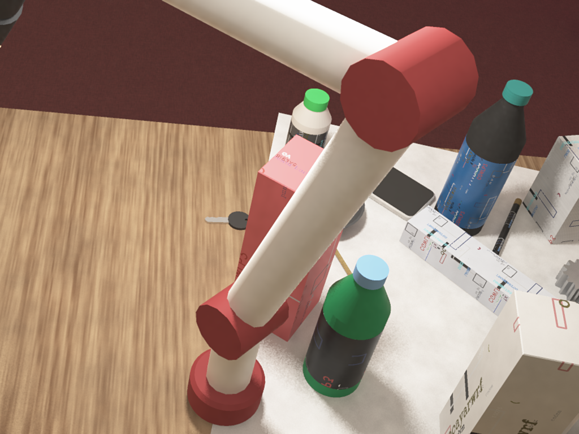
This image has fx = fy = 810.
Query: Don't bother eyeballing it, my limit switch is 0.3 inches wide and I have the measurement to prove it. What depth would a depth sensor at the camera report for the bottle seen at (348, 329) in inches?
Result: 28.8 inches.
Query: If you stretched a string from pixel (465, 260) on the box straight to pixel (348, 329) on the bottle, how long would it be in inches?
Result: 9.9 inches.
